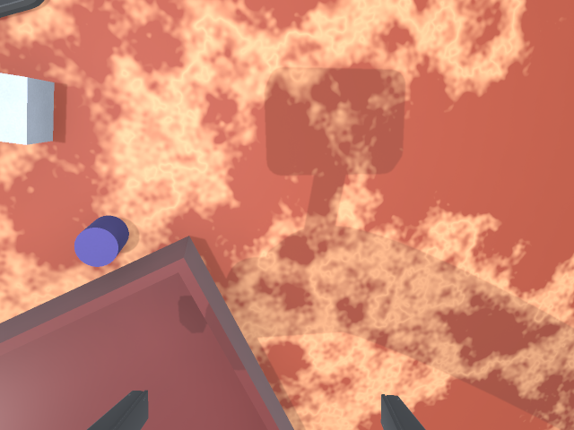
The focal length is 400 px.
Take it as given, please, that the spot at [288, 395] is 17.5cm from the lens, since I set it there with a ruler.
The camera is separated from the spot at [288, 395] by 17.5cm.
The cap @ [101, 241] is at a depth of 13cm.
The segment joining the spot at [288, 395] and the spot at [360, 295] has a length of 5.5cm.
